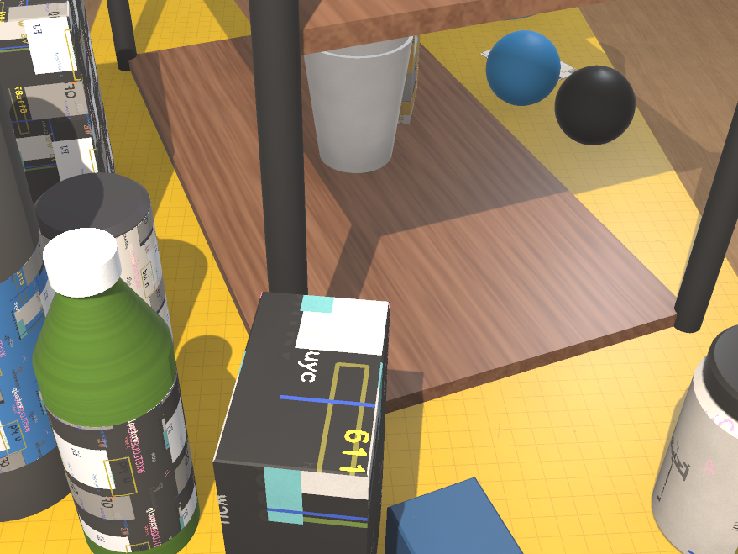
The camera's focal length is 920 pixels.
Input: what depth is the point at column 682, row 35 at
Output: 2518 mm
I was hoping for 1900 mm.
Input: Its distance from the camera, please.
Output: 2518 mm
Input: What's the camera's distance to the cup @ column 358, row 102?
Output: 685 mm
